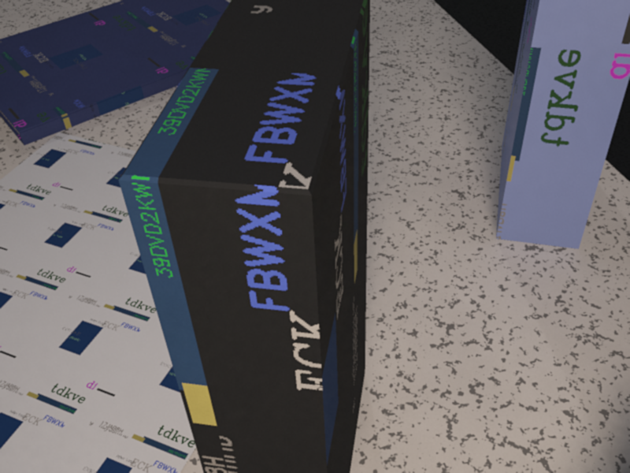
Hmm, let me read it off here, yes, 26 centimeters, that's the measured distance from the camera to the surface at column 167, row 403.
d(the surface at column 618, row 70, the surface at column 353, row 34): 14.9 centimeters.
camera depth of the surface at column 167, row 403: 26 centimeters.
